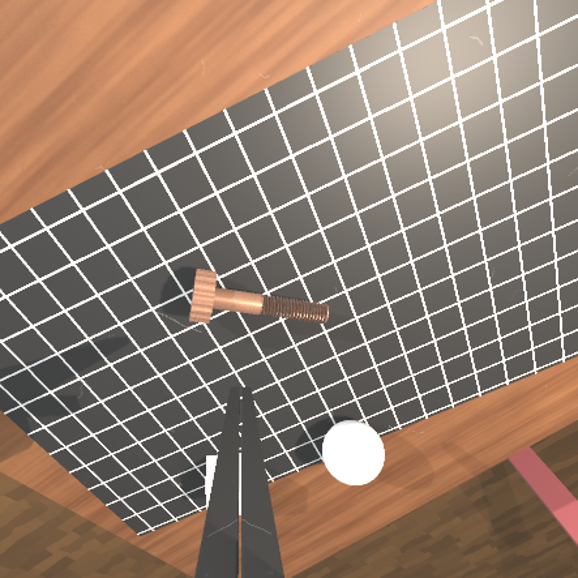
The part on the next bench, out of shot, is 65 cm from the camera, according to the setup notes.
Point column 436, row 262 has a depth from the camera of 24.7 cm.
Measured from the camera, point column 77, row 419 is 25.4 cm away.
